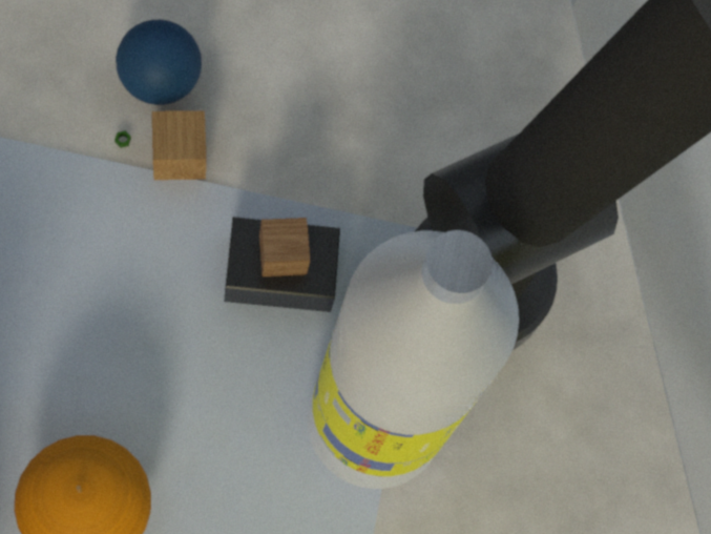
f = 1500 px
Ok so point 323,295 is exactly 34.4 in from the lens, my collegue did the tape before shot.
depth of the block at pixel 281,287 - 34.4 in
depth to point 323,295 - 34.4 in
